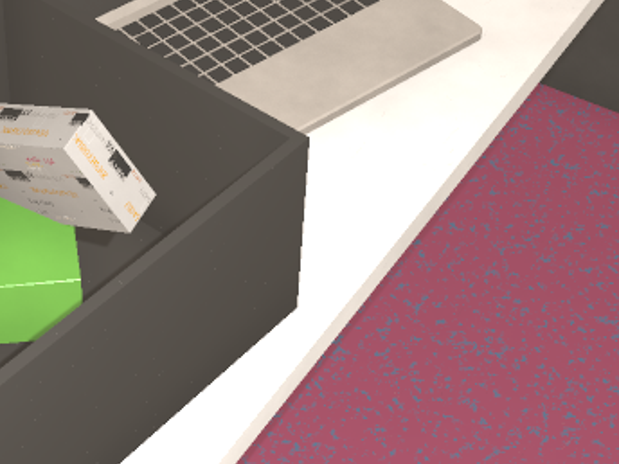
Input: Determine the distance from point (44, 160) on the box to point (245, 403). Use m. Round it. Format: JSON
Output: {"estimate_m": 0.2}
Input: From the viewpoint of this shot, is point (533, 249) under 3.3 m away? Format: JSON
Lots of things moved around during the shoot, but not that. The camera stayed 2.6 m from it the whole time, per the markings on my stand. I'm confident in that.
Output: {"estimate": true}
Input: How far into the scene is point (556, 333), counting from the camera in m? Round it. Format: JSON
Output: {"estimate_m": 2.5}
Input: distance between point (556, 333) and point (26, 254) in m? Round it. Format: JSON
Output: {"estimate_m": 1.2}
